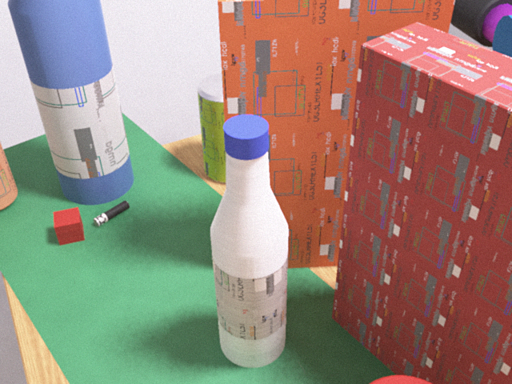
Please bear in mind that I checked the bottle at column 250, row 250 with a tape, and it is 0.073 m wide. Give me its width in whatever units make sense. 0.073 m.
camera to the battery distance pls 0.837 m.
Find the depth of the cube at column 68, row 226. 0.786 m.
